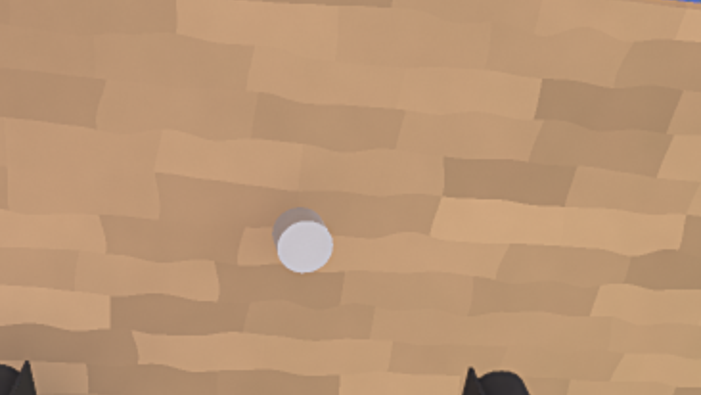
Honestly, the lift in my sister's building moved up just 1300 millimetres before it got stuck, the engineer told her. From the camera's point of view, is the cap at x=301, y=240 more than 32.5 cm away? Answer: No
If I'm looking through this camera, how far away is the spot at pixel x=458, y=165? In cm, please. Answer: 21.9 cm
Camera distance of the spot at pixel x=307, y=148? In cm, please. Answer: 20.5 cm
